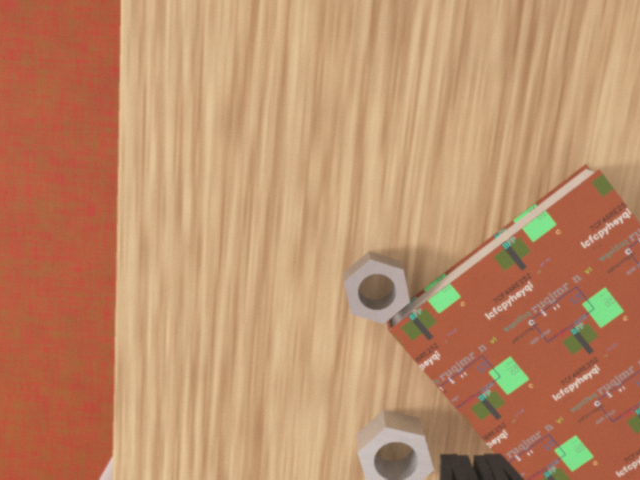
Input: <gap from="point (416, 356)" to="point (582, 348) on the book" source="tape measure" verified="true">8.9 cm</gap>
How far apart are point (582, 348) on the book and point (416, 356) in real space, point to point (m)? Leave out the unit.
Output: 0.089
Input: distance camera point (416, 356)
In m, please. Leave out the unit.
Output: 0.371
